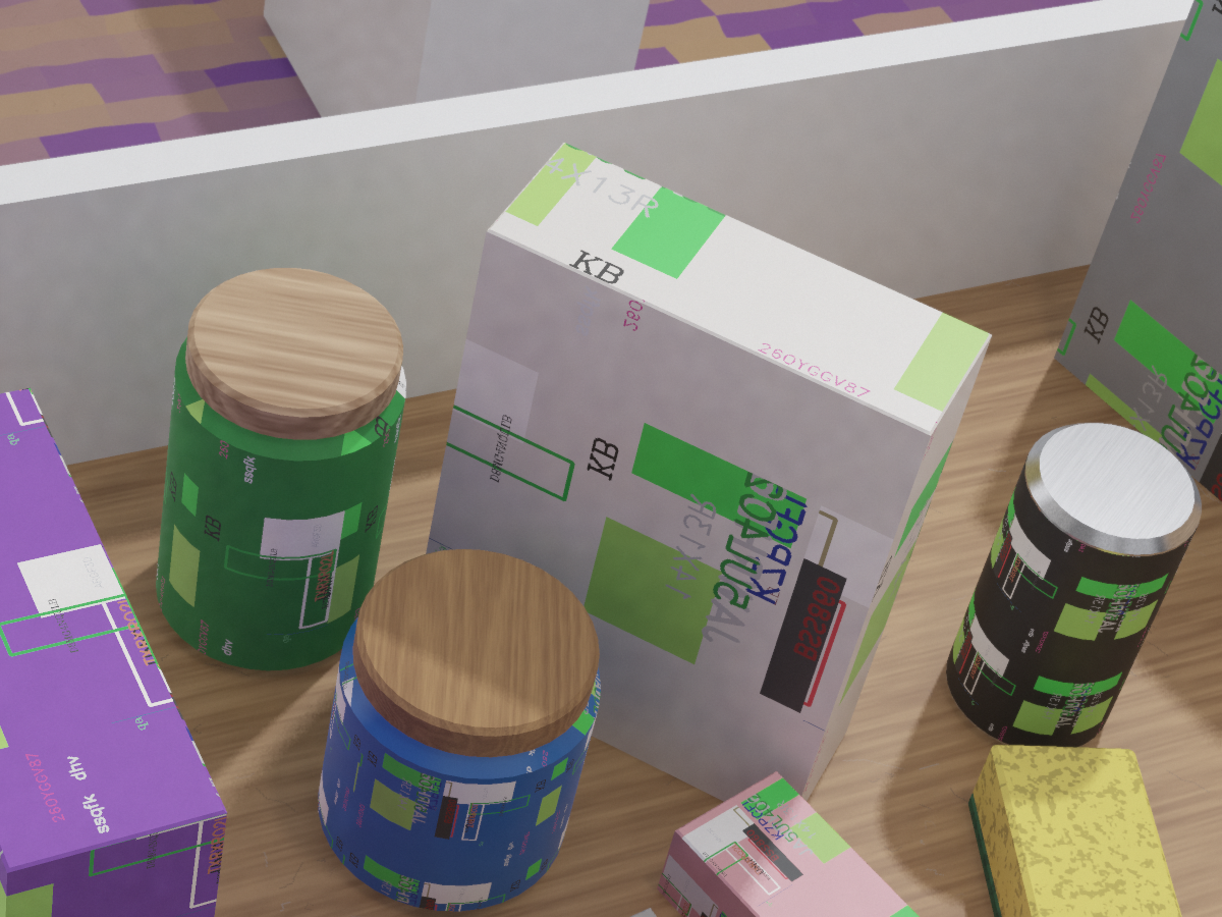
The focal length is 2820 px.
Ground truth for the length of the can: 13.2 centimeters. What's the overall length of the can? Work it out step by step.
Actual span = 13.2 cm, as given
Answer: 13.2 cm
